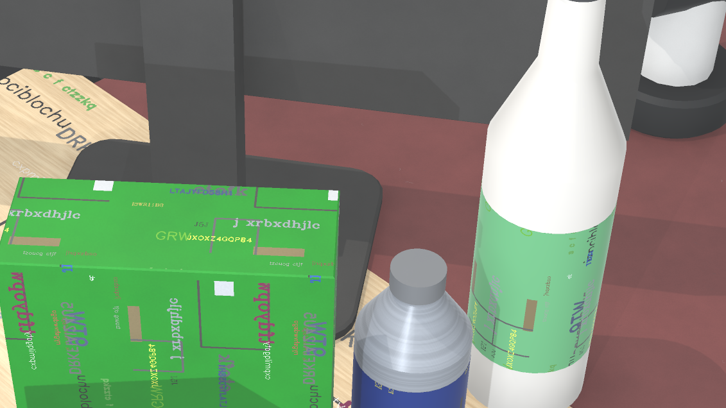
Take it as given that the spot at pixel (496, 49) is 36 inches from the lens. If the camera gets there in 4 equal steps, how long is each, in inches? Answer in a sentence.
It works out to 9 inches.
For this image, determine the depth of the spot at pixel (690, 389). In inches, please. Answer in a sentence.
The distance from the camera to the spot at pixel (690, 389) is 38.1 inches.
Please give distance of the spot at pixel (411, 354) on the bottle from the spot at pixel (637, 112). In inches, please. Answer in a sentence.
The direct distance between the spot at pixel (411, 354) on the bottle and the spot at pixel (637, 112) works out to 15.8 inches.
